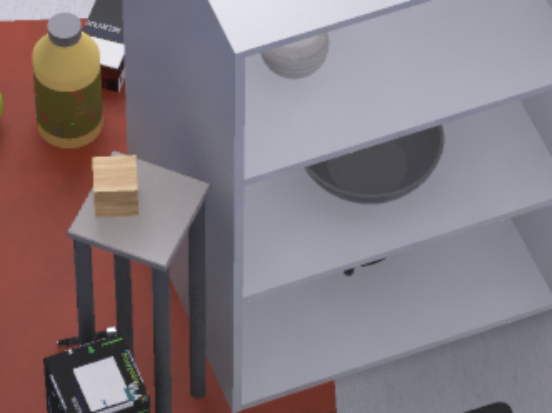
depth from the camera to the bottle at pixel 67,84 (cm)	316
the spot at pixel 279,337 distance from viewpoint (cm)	311
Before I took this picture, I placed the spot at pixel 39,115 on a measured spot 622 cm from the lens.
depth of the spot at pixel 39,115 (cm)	622
